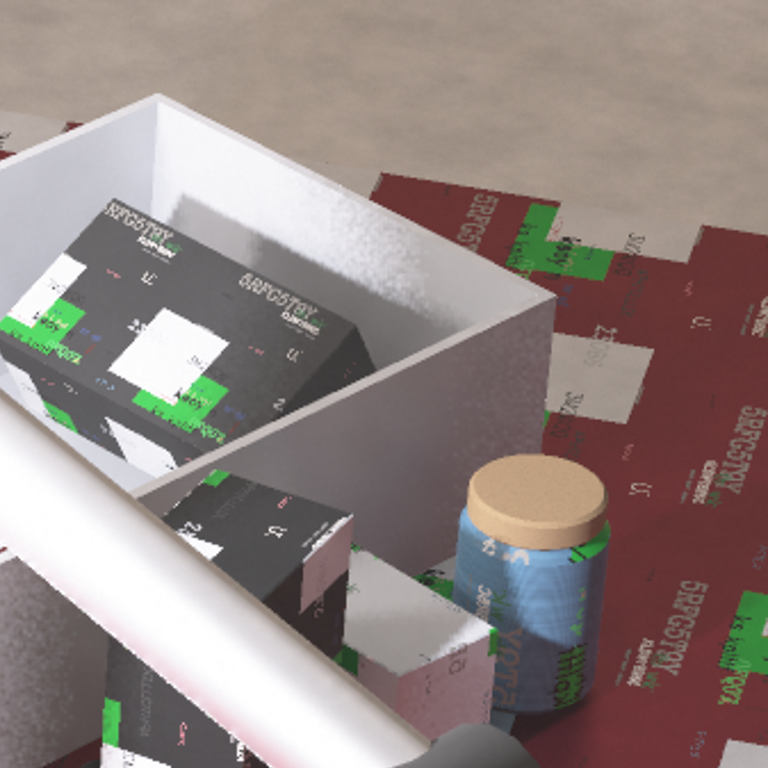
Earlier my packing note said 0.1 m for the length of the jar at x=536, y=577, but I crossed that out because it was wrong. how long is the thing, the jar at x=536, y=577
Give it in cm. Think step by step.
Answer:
Distance from the camera ≈ 293.0 cm
Edge pixels: (515, 711), (542, 458)
Apparent size = √((542 − 515)² + (711 − 458)²) = 254 px
Focal length ≈ 6520 px
Physical size = distance from the camera × apparent size / focal length = 293.0 × 254 / 6520 = 11.4 cm
